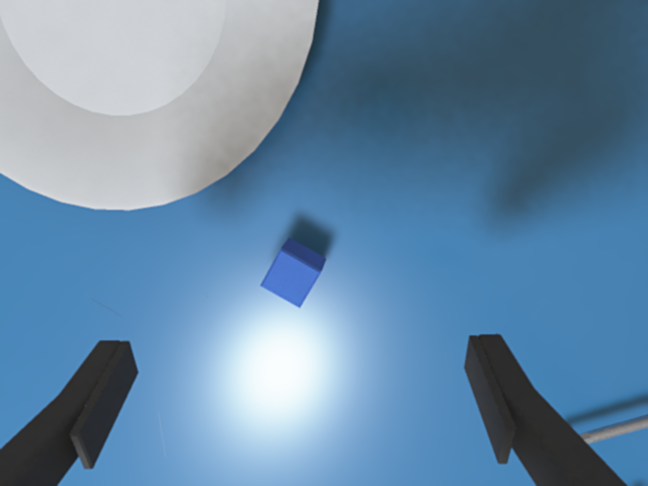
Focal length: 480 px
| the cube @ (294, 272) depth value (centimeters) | 18 |
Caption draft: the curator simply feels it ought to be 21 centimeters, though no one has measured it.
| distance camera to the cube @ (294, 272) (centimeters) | 18 |
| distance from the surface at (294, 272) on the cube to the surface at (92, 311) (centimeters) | 10.1 |
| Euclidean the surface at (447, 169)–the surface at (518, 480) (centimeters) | 14.3 |
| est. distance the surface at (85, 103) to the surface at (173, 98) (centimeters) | 3.6 |
